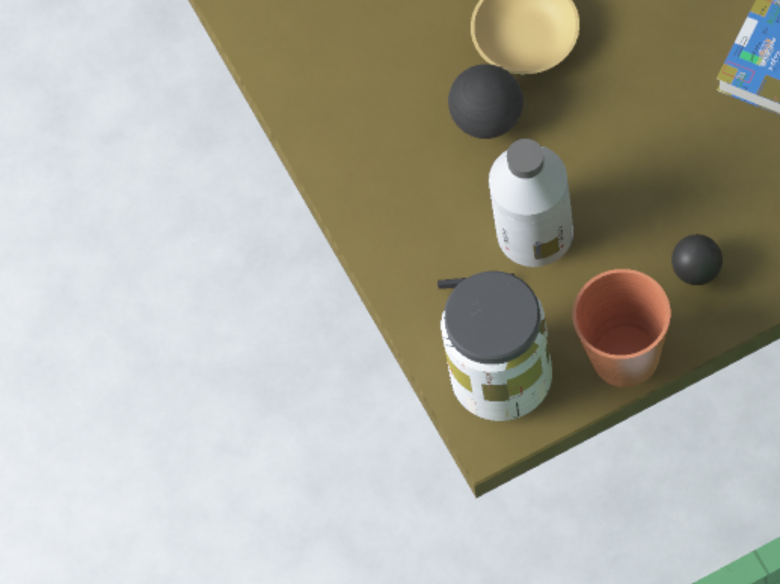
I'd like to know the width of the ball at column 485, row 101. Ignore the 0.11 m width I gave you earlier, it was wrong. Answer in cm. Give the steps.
Depth ~ 382.6 cm
Edge pixels: (448, 101), (522, 101)
Span in the image = 522 - 448 = 74 px
Focal length ~ 4550 px
Real span = depth * span in the image / focal length = 382.6 * 74 / 4550 = 6.2 cm
